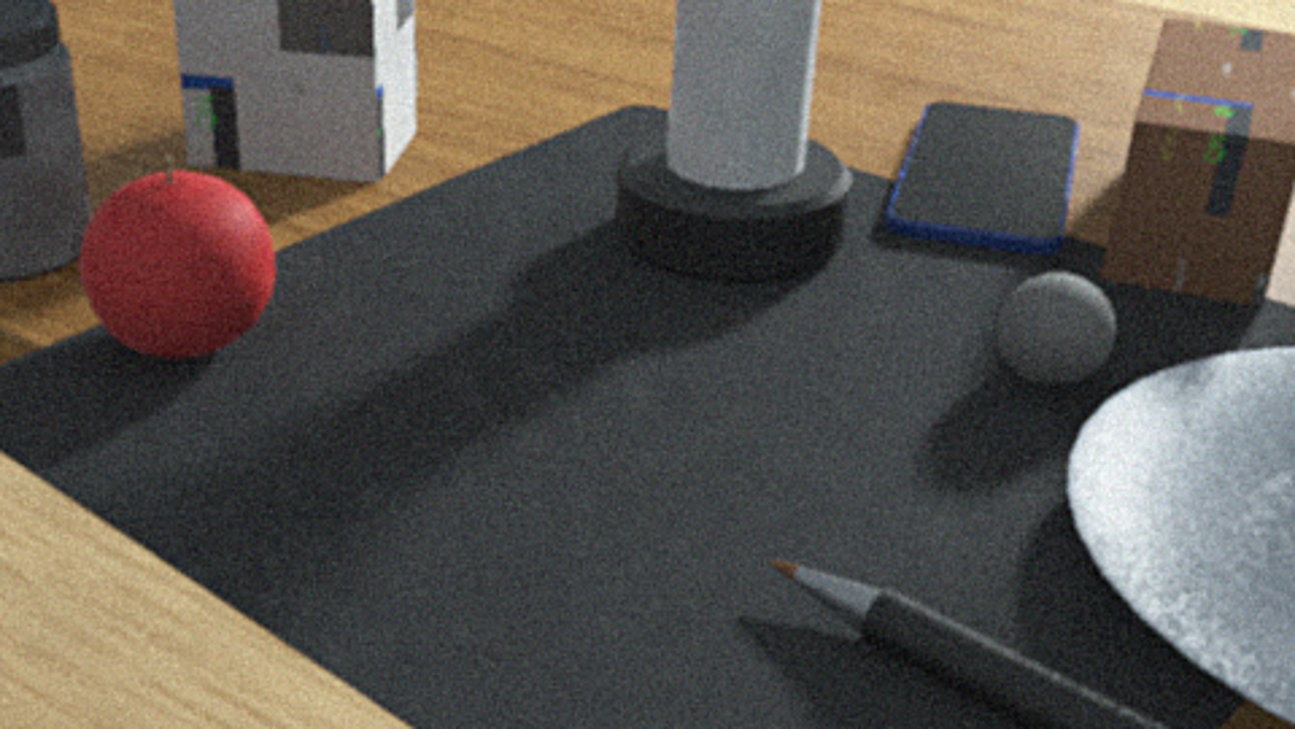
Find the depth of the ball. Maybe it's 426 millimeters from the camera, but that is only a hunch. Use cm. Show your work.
True size ~ 3.8 cm
Edge pixels: (999, 329), (1112, 329)
Size in pixels = 1112 - 999 = 113 px
Focal length ~ 1680 px
Depth = focal length * true size / size in pixels = 1680 * 3.8 / 113 = 56.5 cm
